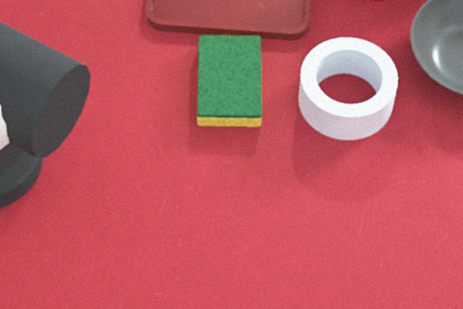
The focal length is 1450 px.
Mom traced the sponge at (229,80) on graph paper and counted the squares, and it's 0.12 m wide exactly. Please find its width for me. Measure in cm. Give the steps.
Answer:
Real size = 12.0 cm (given)
No estimate is needed, so the answer is 12.0 cm.
